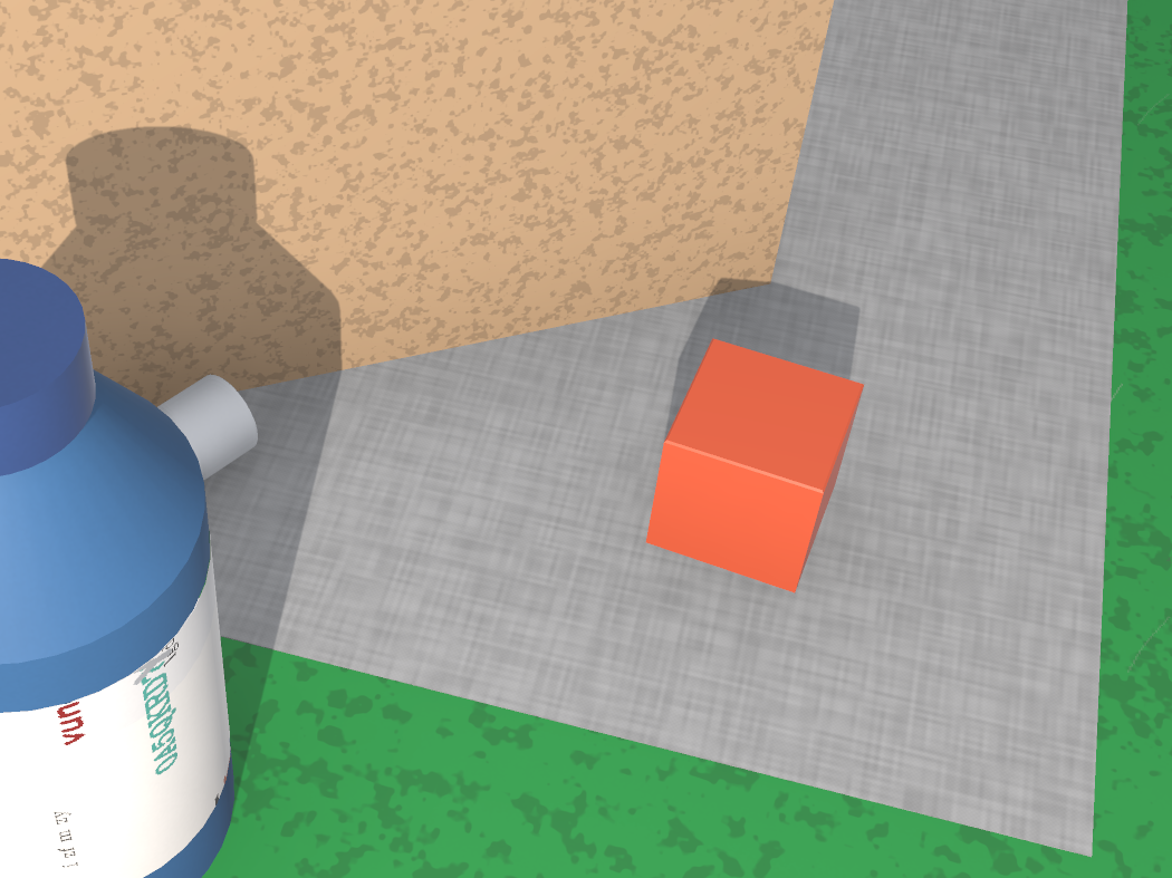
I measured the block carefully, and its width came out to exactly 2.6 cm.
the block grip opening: 2.6 cm.
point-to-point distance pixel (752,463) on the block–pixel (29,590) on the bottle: 12.3 cm.
